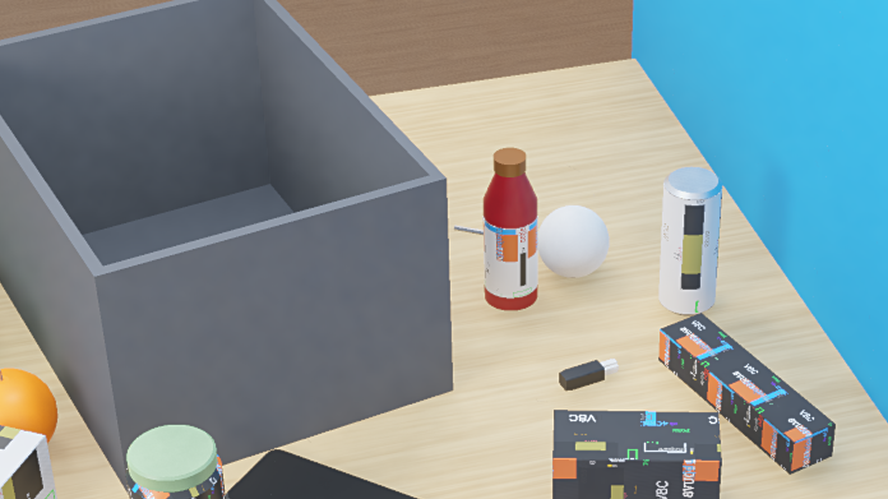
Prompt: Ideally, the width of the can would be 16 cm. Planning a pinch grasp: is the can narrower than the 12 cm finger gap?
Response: Yes.

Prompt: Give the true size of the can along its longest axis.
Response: 14 cm.

